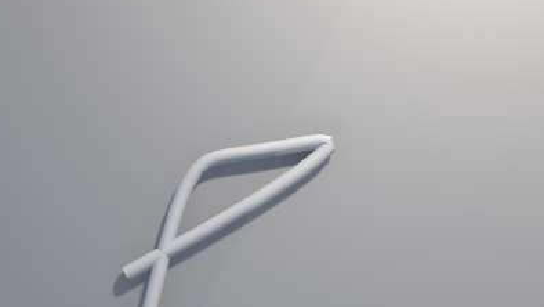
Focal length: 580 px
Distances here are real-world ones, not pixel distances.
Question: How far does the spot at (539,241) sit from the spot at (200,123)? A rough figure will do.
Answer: ~6 in

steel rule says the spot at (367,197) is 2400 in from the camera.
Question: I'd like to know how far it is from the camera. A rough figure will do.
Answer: That 2400 in doesn't fit this picture. I'd estimate 10 in.

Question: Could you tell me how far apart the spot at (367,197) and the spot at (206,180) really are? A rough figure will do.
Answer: ~3 in

